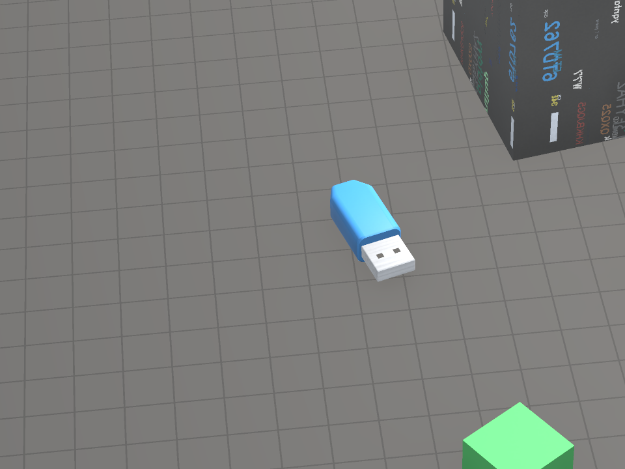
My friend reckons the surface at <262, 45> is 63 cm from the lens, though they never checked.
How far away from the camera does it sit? 70.1 cm
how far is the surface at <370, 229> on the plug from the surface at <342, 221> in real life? 1.1 cm
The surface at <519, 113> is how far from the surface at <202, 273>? 10.9 cm
